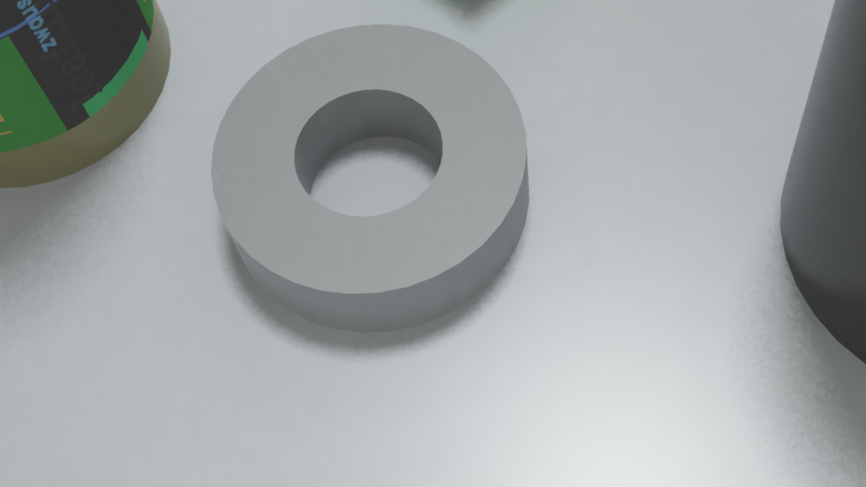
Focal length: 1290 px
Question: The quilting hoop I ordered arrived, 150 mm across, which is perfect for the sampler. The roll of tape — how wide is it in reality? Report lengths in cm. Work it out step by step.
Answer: Distance from the camera ≈ 27.4 cm
Endpoints: (236, 247), (518, 106)
Span in pixels = sqrt((518 - 236)^2 + (247 - 106)^2) = 315 px
Real span = distance from the camera * span in pixels / focal length = 27.4 * 315 / 1290 = 6.7 cm
